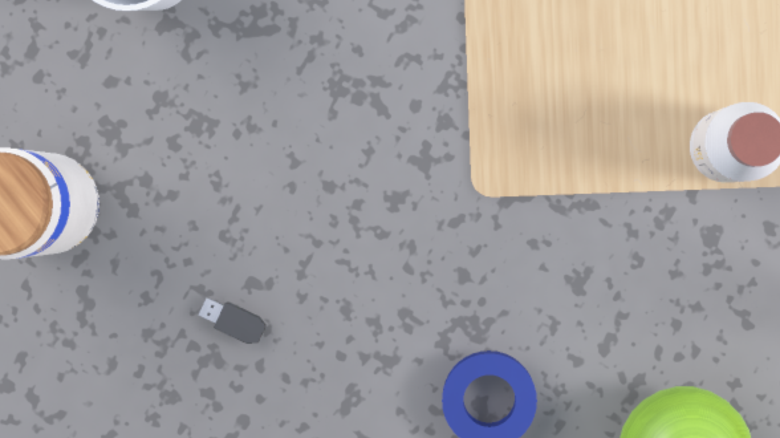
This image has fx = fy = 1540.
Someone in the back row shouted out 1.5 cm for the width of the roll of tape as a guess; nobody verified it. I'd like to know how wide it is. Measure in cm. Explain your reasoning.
Distance: about 93.9 cm
Opposite edges: (455, 433), (522, 366)
Apparent size = sqrt((522 - 455)^2 + (433 - 366)^2) = 95 px
Actual size = distance * apparent size / focal length = 93.9 * 95 / 1540 = 5.8 cm
